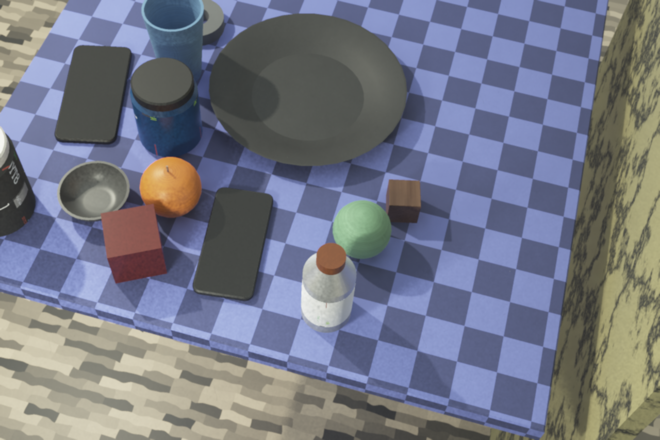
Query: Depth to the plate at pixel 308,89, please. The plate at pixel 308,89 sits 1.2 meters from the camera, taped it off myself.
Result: 1.2 meters.
